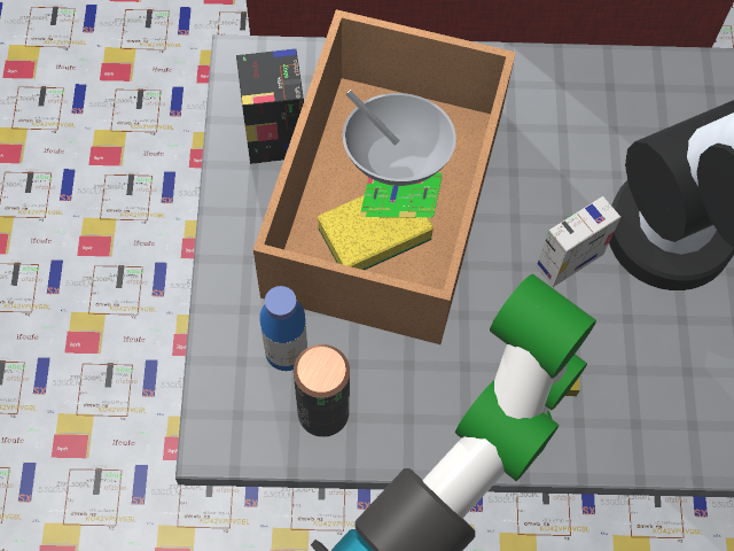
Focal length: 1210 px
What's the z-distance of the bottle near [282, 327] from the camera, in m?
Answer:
1.172 metres
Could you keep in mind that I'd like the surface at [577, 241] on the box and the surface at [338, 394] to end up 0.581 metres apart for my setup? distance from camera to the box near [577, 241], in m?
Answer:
1.235 metres
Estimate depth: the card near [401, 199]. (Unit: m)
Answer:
1.297 metres
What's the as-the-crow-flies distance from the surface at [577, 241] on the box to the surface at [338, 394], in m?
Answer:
0.3 metres
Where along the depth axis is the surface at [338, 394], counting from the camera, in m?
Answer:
1.131 metres
